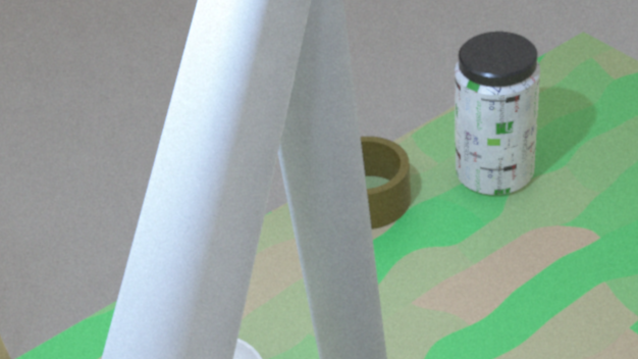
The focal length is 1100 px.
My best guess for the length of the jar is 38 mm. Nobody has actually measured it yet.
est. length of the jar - 164 mm
